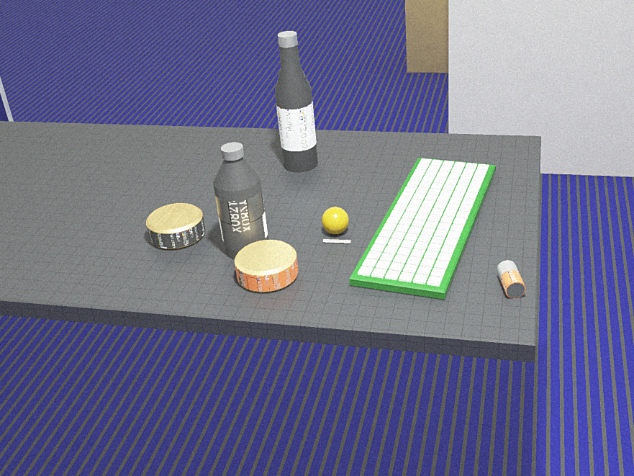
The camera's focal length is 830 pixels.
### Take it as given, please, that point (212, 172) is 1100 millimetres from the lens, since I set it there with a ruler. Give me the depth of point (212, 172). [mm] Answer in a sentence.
Seen from the camera, point (212, 172) lies at a depth of 1100 millimetres.

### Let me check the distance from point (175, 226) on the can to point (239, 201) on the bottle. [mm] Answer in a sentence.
The 3D distance between point (175, 226) on the can and point (239, 201) on the bottle comes to 101 millimetres.

